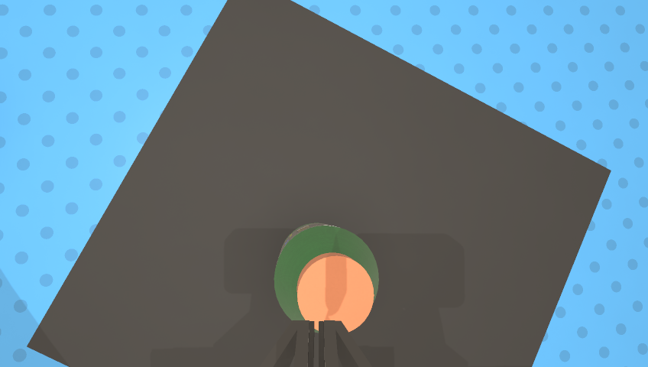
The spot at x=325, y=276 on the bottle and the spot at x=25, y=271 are 22 cm apart.
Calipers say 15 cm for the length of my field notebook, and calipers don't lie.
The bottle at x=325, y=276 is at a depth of 14 cm.
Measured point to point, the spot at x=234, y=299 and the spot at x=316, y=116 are 14 cm apart.
